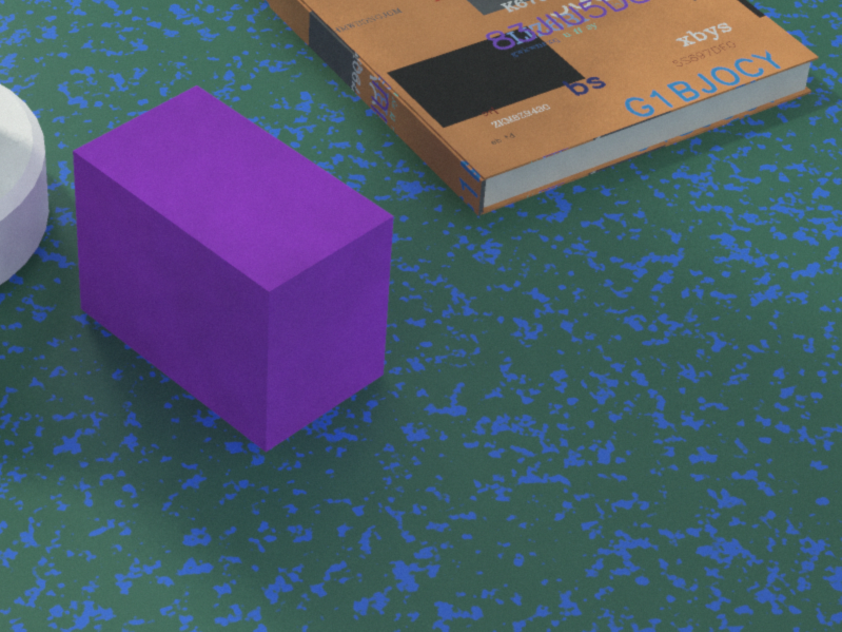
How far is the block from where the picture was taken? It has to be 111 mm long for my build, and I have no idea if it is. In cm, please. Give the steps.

True size ≈ 12.4 cm
Edge pixels: (84, 144), (381, 374)
Size in the image = √((381 - 84)² + (374 - 144)²) = 376 px
Focal length ≈ 2300 px
Depth = focal length · true size / size in the image = 2300 · 12.4 / 376 = 75.9 cm
